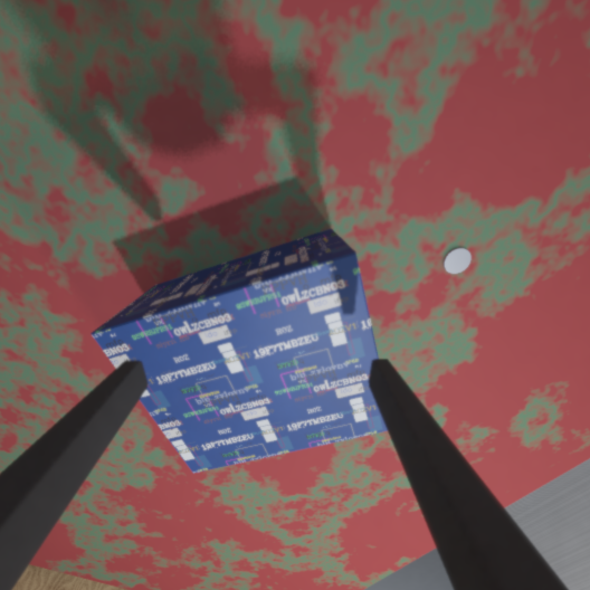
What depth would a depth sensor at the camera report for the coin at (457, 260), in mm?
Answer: approximately 183 mm
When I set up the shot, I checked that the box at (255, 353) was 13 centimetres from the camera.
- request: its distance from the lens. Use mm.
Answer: 130 mm
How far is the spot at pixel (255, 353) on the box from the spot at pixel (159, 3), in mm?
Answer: approximately 183 mm
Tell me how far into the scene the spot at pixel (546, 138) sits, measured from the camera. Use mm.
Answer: approximately 159 mm
